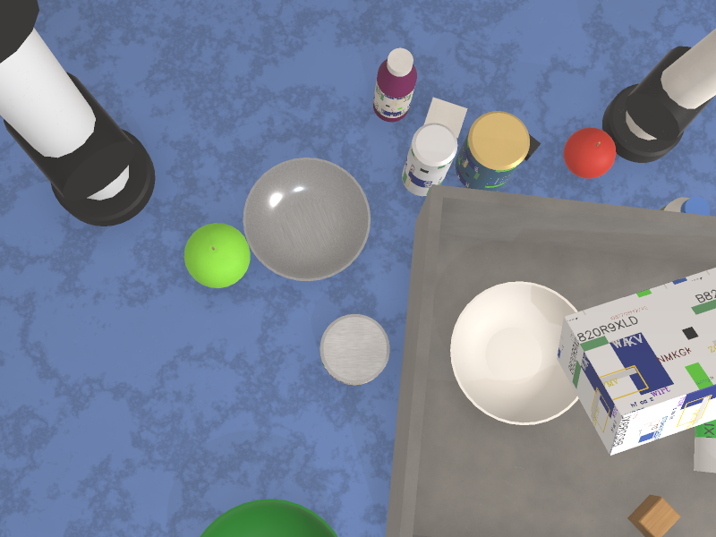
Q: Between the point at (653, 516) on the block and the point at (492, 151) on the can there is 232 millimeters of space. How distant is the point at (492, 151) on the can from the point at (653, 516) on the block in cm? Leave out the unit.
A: 23.2
